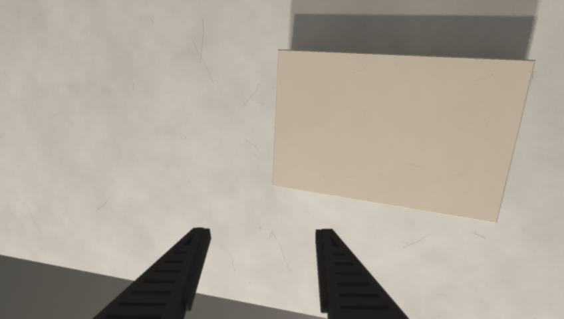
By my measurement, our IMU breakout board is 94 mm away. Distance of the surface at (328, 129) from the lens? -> 271 mm
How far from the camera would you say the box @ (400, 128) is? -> 253 mm
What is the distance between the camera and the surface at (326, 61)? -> 258 mm
